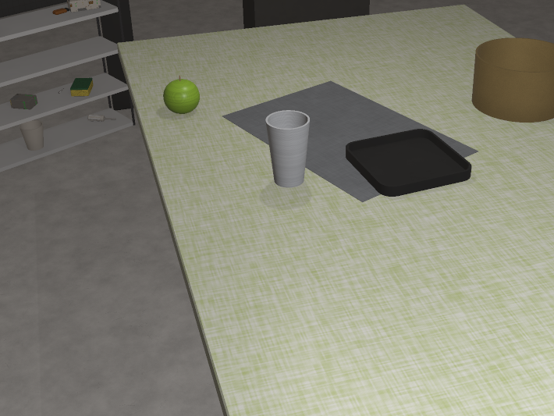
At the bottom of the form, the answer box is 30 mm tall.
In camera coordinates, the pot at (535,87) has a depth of 1355 mm.
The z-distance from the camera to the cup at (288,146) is 1177 mm.
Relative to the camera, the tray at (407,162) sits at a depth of 1272 mm.
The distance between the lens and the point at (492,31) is 1787 mm.
